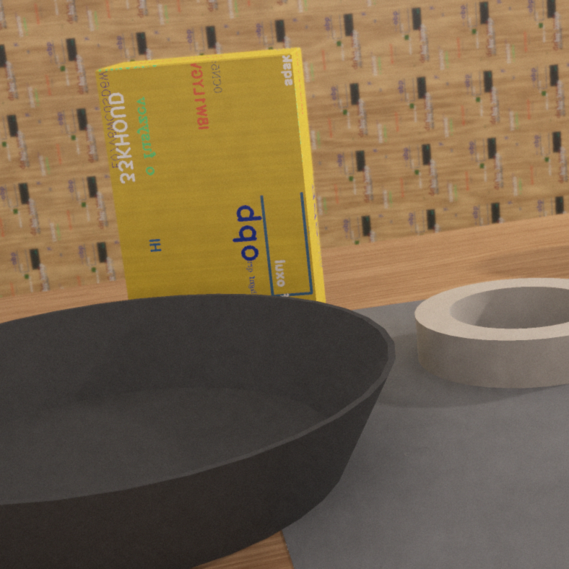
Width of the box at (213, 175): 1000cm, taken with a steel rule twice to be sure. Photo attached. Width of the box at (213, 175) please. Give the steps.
1000cm can't be right, so I'll go by the picture.
Distance ≈ 59.2 cm
Edges: (113, 193), (312, 173)
Size in pixels = √((312 − 113)² + (193 − 173)²) = 200 px
Focal length ≈ 1120 px
Physical size = distance × size in pixels / focal length = 59.2 × 200 / 1120 = 10.6 cm
